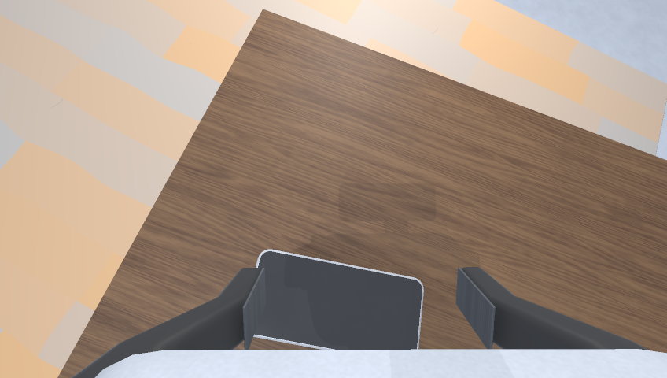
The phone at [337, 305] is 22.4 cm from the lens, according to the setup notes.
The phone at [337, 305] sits 22.4 cm from the camera.
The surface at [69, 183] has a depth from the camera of 23.5 cm.
